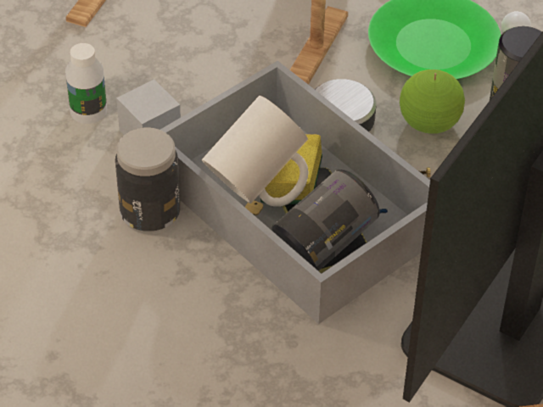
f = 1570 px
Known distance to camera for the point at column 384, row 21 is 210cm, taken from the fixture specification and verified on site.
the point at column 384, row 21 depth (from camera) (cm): 210
